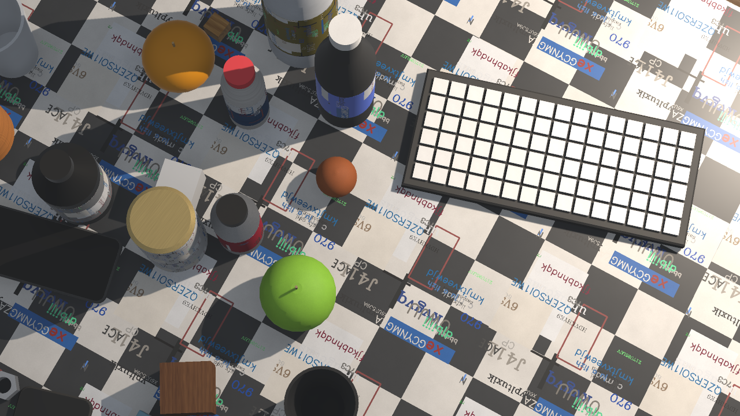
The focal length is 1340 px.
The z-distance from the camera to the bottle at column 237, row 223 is 128 cm.
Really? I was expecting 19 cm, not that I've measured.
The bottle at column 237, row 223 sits 128 cm from the camera.
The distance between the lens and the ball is 137 cm.
